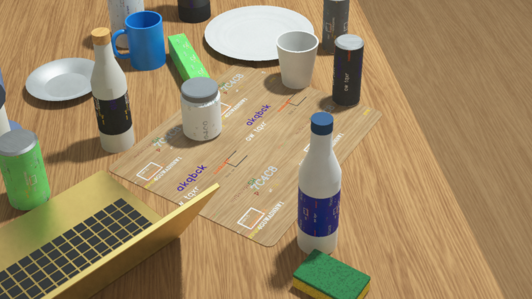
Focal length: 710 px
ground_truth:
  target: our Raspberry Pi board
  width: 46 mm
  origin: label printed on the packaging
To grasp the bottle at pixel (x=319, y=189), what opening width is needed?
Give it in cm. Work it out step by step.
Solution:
Distance from the camera ≈ 98.6 cm
Opposite edges: (298, 182), (340, 183)
Apparent span = √((340 - 298)² + (183 - 182)²) = 42 px
Physical span = distance from the camera · apparent span / focal length = 98.6 · 42 / 710 = 5.8 cm
